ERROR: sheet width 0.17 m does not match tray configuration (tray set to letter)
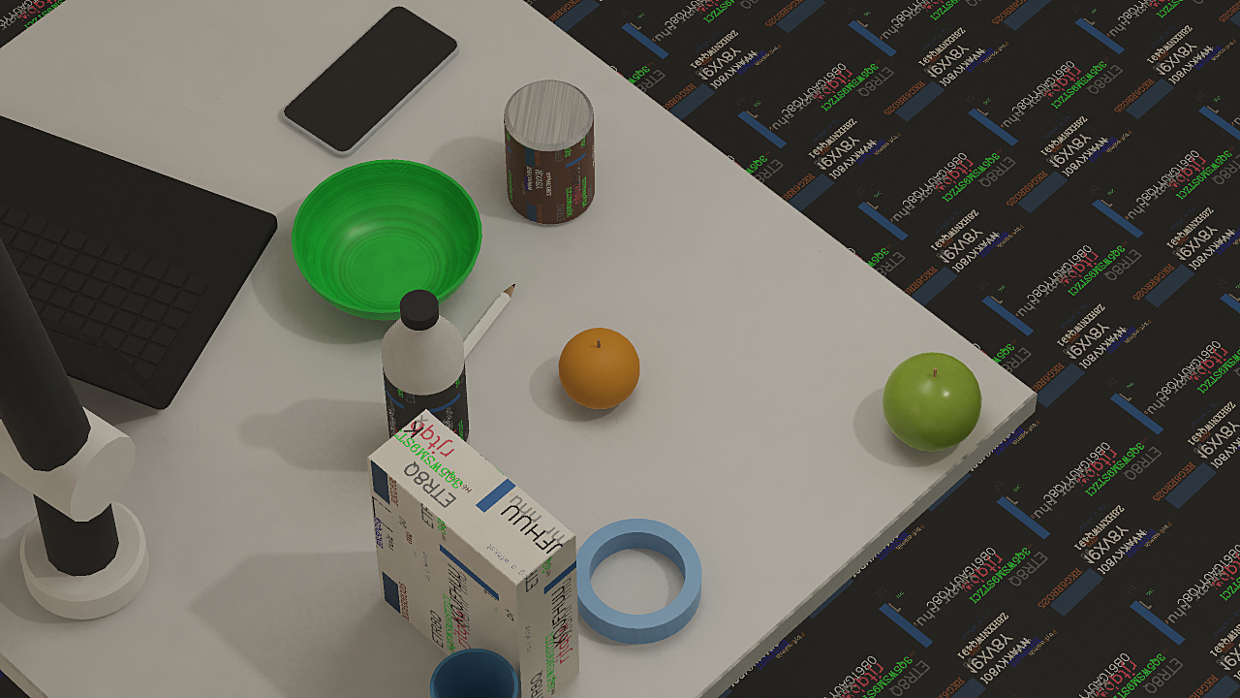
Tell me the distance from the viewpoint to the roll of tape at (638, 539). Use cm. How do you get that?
Actual size ≈ 9.6 cm
Edges: (577, 581), (700, 581)
Size in the image = 700 - 577 = 123 px
Focal length ≈ 4060 px
Distance from the camera = focal length * actual size / size in the image = 4060 * 9.6 / 123 = 316.9 cm
